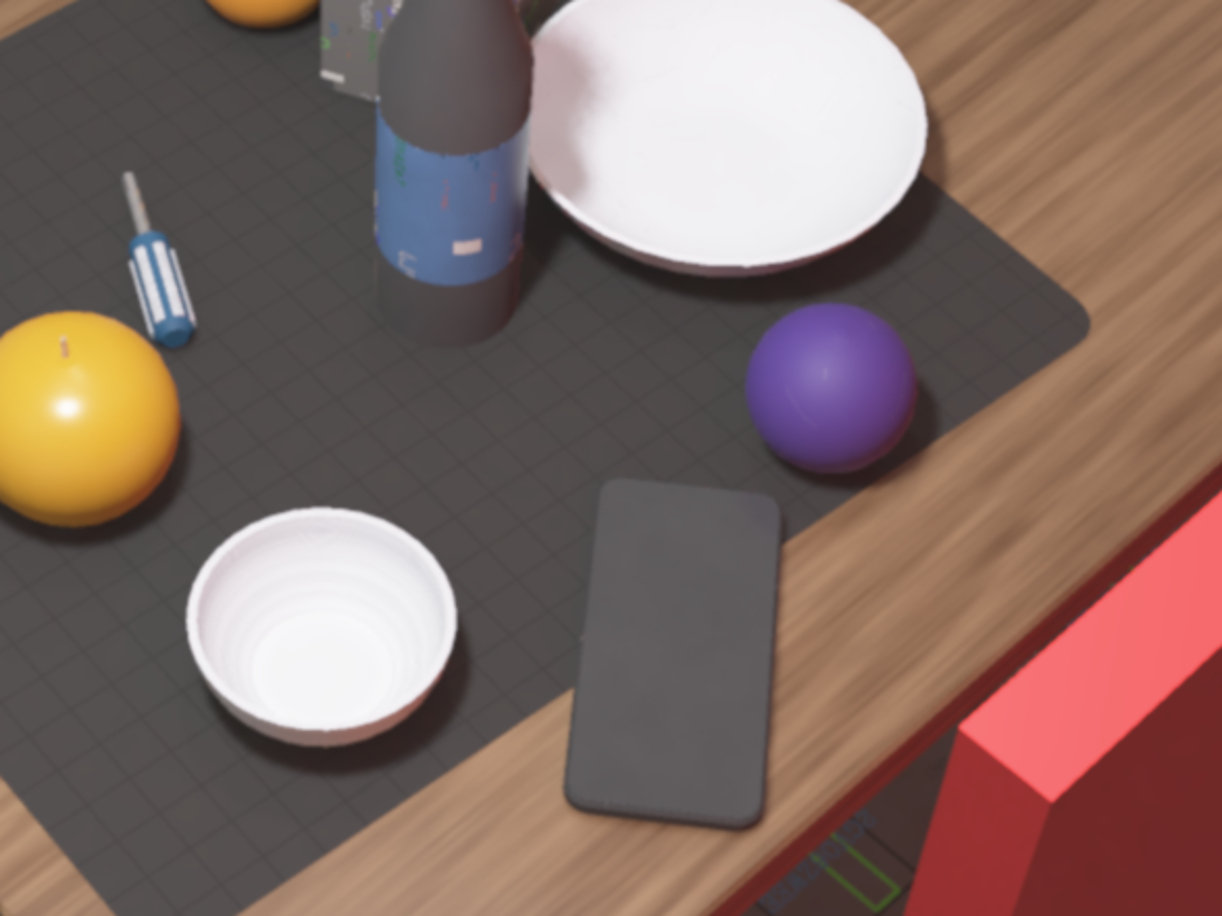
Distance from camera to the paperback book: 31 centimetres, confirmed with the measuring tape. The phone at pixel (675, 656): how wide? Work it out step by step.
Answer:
Depth ≈ 115.0 cm
Opposite edges: (578, 643), (773, 665)
Size in the image = √((773 - 578)² + (665 - 643)²) = 196 px
Focal length ≈ 3050 px
Real size = depth · size in the image / focal length = 115.0 · 196 / 3050 = 7.4 cm
